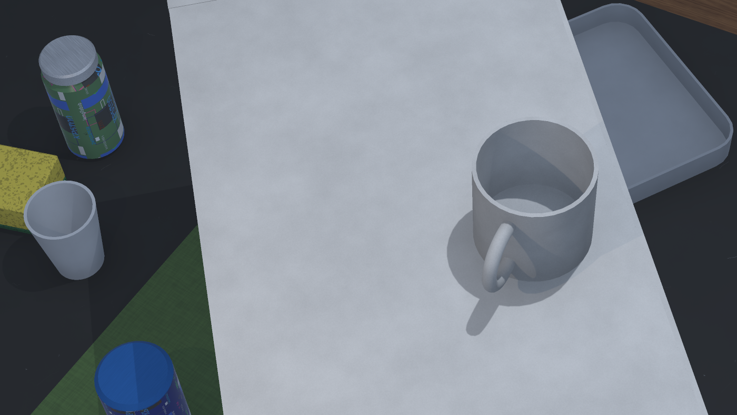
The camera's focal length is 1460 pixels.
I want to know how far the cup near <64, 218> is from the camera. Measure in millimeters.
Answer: 1410 millimetres.
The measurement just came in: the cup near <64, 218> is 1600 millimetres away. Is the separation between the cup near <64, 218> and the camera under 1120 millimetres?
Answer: No.
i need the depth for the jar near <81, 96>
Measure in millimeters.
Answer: 1605 millimetres.
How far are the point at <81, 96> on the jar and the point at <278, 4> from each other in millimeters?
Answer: 359 millimetres.
